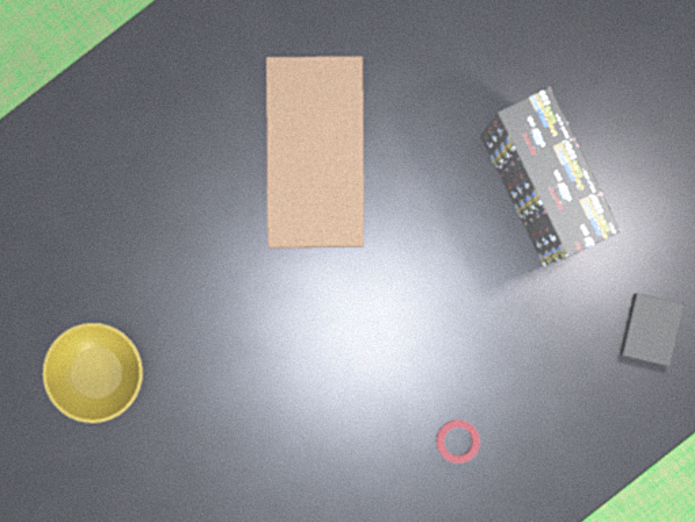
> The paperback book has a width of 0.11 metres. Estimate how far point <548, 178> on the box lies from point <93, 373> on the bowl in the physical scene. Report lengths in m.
Around 0.57 metres, point to point.
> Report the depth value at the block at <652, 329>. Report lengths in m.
2.08 metres, roughly.
